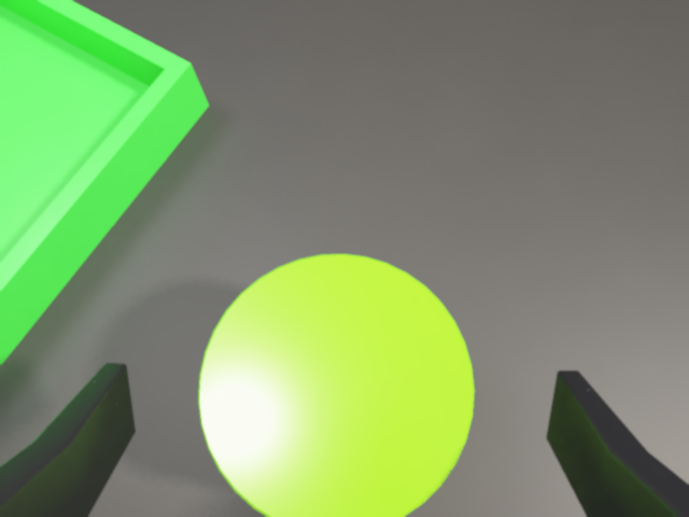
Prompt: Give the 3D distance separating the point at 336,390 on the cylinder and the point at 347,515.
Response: 2.2 centimeters

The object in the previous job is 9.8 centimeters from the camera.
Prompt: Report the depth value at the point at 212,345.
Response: 11.4 centimeters

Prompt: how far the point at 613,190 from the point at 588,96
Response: 3.6 centimeters

